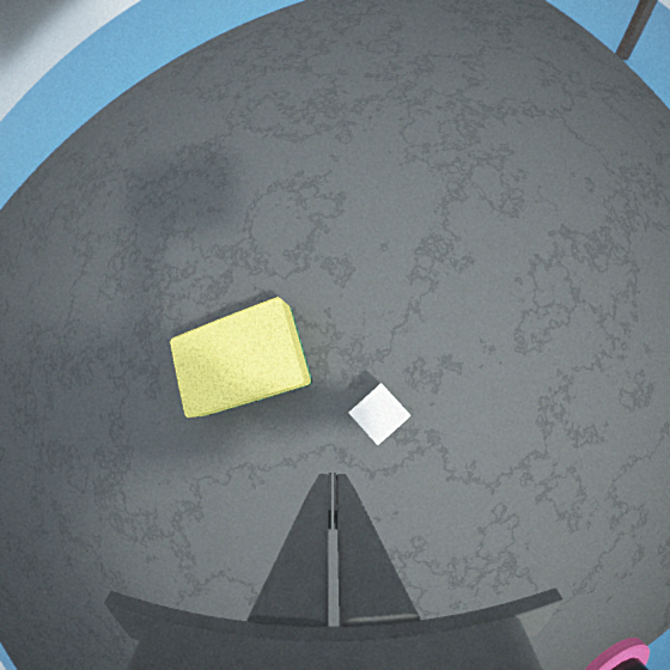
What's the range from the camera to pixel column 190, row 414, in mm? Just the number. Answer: 244
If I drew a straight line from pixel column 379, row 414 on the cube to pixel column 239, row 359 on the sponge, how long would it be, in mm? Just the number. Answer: 108
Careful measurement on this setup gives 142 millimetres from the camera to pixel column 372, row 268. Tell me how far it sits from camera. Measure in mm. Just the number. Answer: 142
